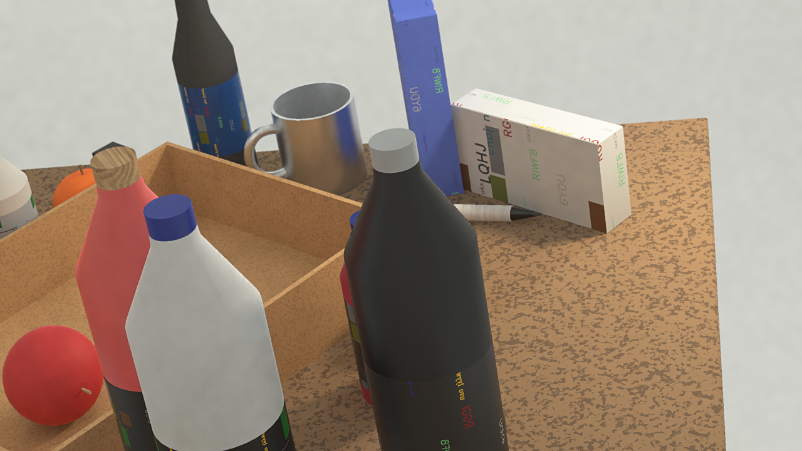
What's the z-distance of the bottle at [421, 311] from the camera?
114.4 cm
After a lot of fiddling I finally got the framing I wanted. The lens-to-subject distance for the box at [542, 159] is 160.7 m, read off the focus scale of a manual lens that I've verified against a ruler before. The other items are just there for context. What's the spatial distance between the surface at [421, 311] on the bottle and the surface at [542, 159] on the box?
49 cm
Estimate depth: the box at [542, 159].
I think there's been a mix-up: it looks like 160.7 cm, not 160.7 m.
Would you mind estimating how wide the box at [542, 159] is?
9.9 cm
